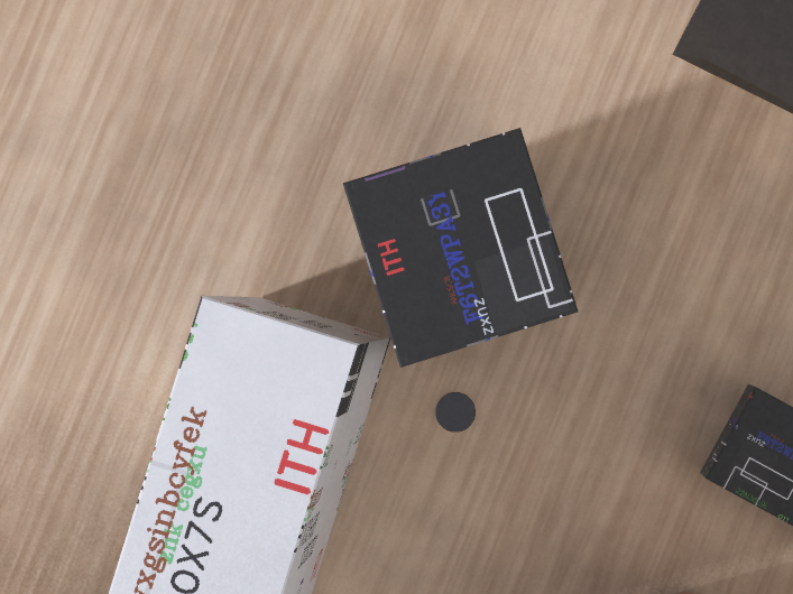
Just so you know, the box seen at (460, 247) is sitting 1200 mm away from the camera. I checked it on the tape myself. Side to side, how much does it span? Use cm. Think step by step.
Depth = 120.0 cm (your figure)
Endpoints: (371, 275), (549, 219)
Apparent size = √((549 - 371)² + (275 - 219)²) = 187 px
Focal length ≈ 2560 px
True size = depth · apparent size / focal length = 120.0 · 187 / 2560 = 8.8 cm
